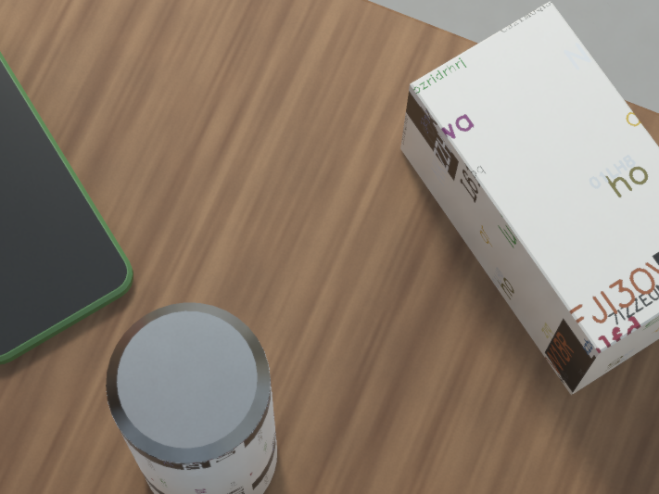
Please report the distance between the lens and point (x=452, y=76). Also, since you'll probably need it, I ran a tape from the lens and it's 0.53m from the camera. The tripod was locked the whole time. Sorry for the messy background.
0.53m
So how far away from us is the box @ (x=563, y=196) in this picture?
approx. 0.519m
